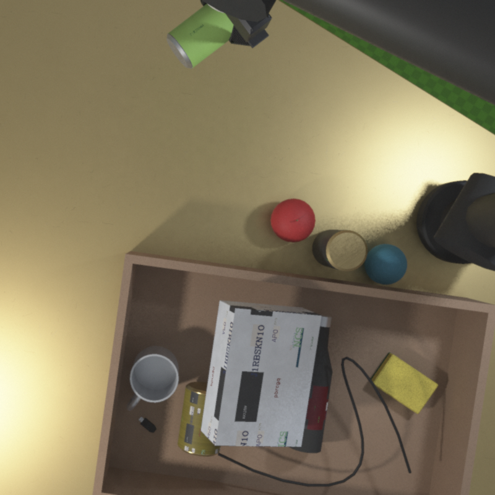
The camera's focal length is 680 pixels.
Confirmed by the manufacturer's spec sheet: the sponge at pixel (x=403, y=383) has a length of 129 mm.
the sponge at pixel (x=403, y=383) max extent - 129 mm.
